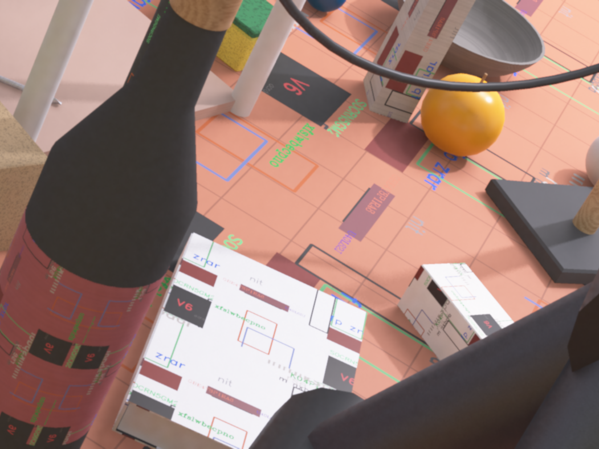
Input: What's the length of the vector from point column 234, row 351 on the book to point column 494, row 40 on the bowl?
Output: 26 in
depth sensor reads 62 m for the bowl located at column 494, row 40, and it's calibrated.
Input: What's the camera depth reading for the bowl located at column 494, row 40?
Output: 62 m can't be right. It looks like about 61.7 in.
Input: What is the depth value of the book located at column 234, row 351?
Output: 39.3 in
